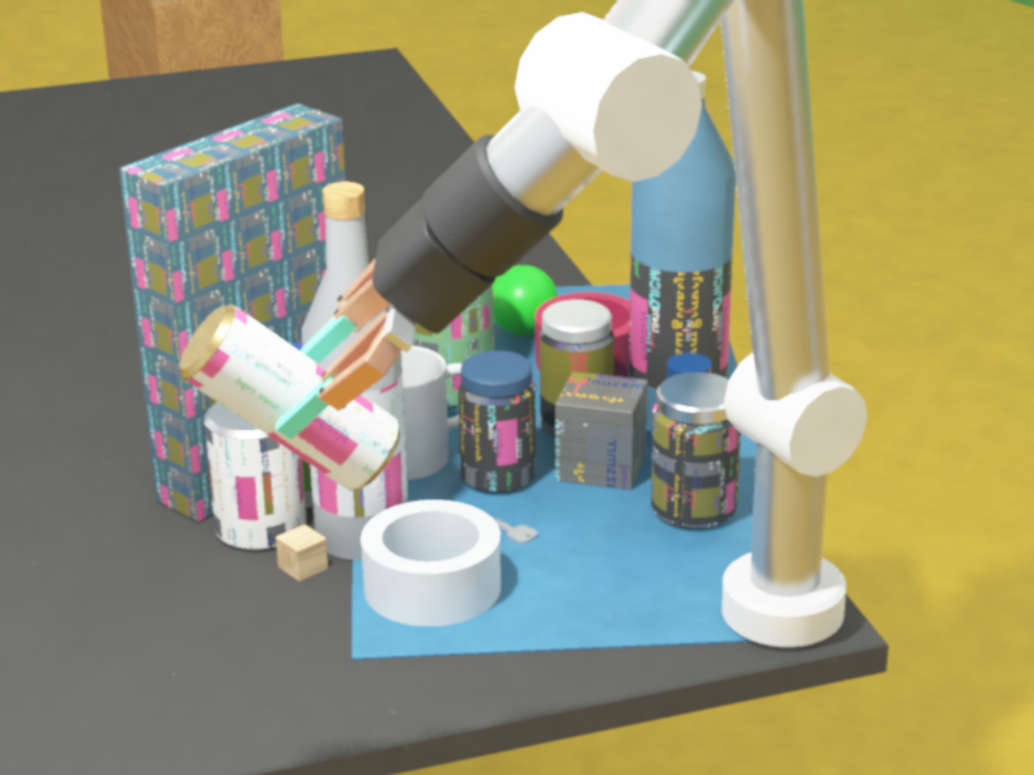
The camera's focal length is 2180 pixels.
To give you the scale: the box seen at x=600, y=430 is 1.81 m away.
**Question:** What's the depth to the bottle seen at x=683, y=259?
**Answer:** 1.83 m.

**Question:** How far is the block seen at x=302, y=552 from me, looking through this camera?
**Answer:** 1.7 m.

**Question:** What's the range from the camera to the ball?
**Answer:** 2.04 m.

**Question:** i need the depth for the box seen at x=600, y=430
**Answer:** 1.81 m.

